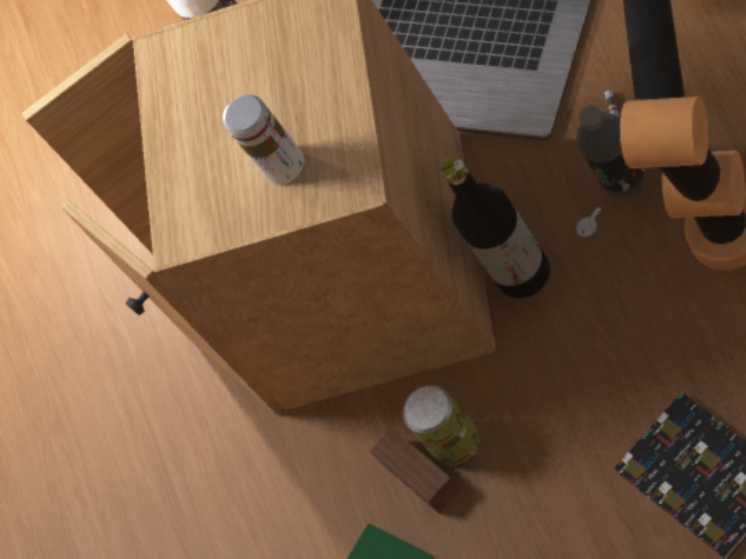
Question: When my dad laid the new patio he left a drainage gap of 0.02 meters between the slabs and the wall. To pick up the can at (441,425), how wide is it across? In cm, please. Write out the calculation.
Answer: Distance from the camera ≈ 330.0 cm
Endpoints: (421, 442), (460, 409)
Apparent span = √((460 - 421)² + (442 - 409)²) = 51 px
Focal length ≈ 2620 px
Real span = distance from the camera × apparent span / focal length = 330.0 × 51 / 2620 = 6.4 cm
